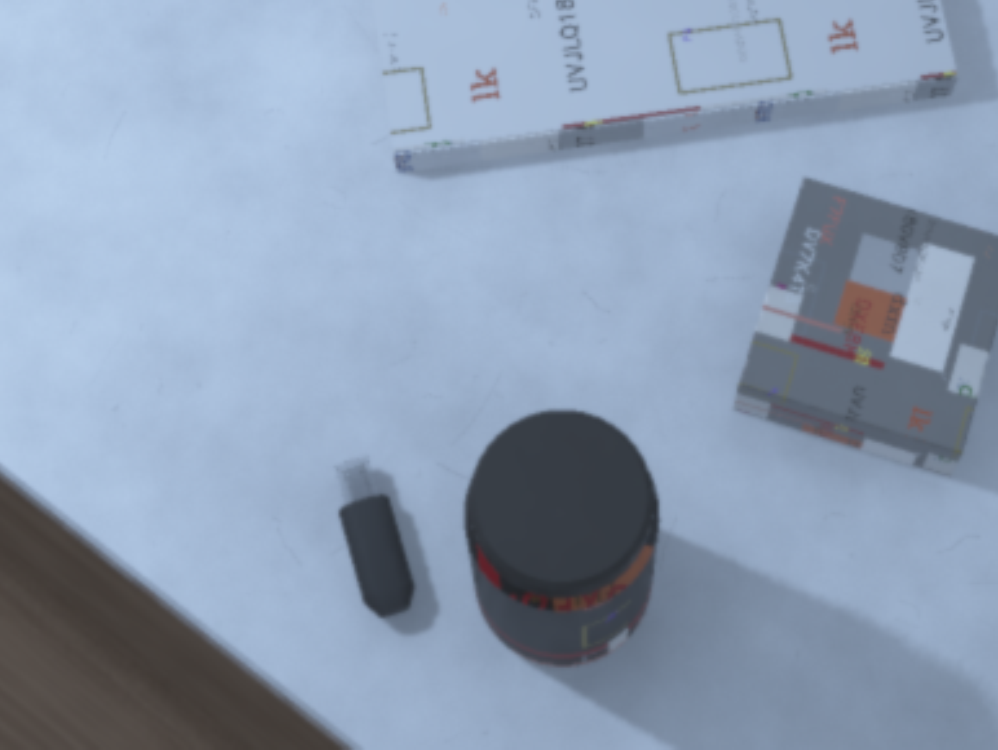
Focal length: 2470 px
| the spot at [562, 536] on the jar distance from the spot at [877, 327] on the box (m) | 0.165 |
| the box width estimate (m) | 0.078 |
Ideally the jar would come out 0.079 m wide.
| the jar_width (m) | 0.056 |
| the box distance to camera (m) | 0.851 |
